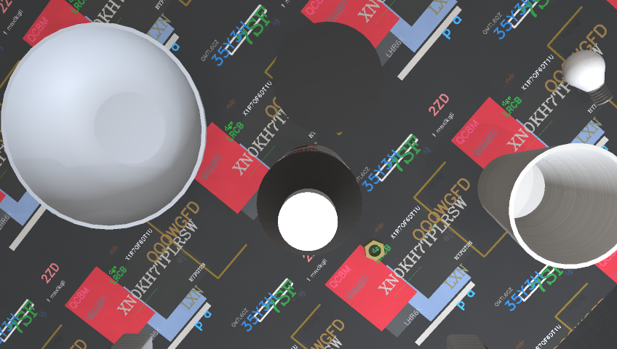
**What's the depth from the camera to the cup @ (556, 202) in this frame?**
35.6 centimeters.

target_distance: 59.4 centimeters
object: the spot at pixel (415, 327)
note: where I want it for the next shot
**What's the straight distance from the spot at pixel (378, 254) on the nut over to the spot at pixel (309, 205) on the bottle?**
18 centimeters.

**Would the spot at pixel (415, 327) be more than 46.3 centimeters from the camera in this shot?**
No.

